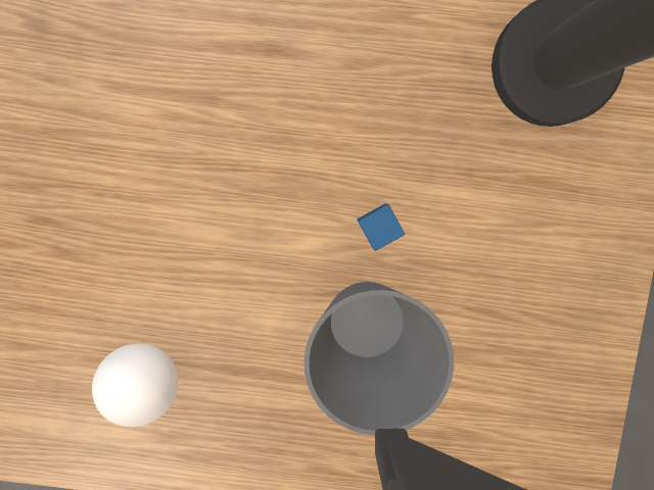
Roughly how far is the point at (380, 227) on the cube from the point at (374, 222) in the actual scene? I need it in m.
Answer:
0.006 m
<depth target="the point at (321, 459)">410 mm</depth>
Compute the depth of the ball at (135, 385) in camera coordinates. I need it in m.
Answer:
0.347 m
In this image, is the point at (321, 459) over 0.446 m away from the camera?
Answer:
nope
